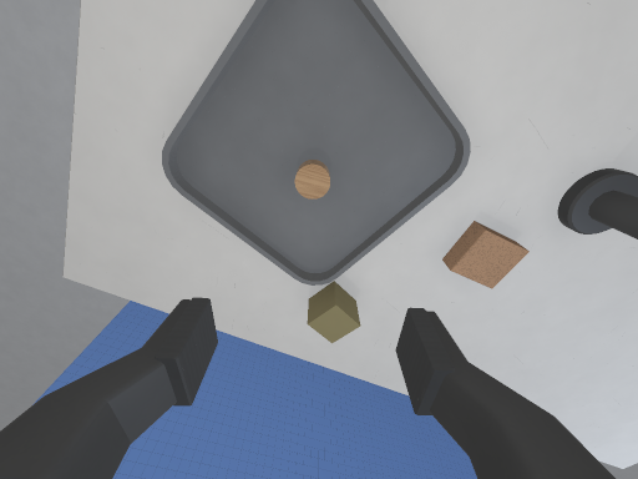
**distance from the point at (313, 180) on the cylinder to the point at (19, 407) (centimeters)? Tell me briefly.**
Estimated: 265cm.

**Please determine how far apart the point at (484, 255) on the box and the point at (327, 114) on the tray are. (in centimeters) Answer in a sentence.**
It comes to 29cm.

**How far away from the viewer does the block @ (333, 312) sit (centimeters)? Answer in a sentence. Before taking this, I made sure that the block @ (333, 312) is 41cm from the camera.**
It's 41cm away.

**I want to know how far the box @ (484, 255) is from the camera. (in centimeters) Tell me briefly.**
Depth: 39cm.

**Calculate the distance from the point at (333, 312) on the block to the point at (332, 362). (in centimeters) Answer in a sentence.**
It comes to 21cm.

